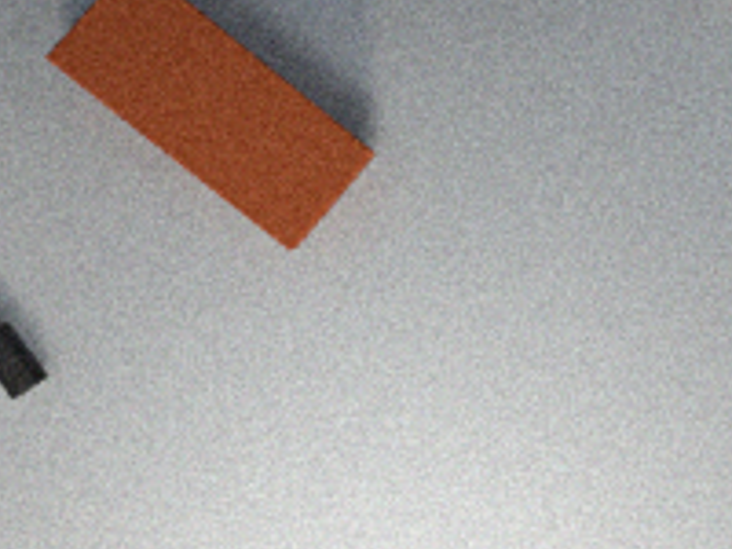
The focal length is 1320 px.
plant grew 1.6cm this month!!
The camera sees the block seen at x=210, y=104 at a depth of 40.6cm.
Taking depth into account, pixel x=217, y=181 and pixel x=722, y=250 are 16.7cm apart.
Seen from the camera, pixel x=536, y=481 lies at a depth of 44.4cm.
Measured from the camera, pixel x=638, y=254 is 44cm away.
